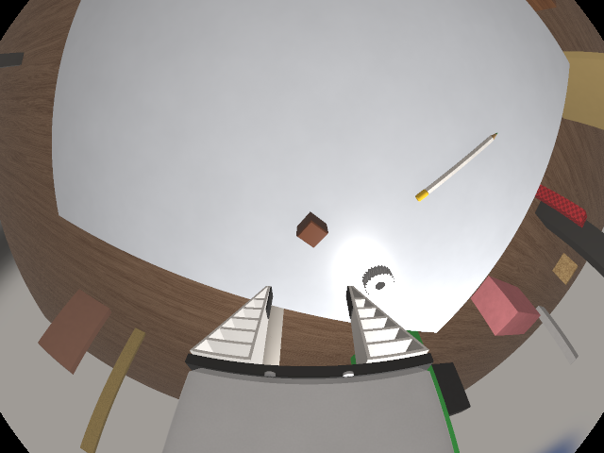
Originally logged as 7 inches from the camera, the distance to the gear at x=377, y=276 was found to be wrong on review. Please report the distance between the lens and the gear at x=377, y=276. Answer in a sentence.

It's 9.5 inches away.

